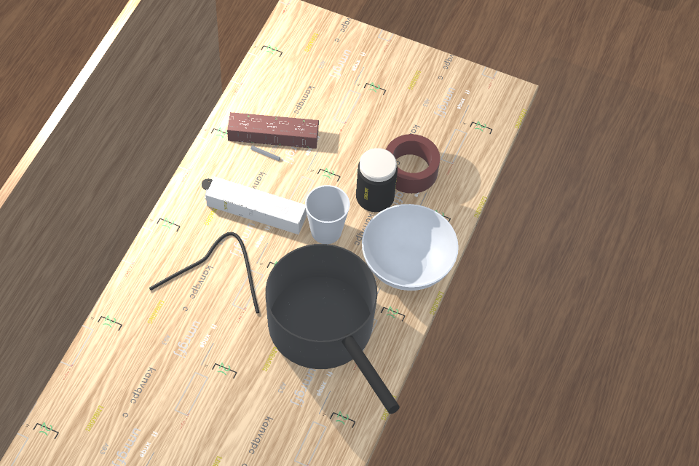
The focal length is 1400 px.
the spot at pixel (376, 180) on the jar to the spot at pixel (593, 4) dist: 1.78 m
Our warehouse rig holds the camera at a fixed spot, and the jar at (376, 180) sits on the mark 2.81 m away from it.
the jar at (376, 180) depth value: 2.81 m
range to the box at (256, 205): 2.86 m
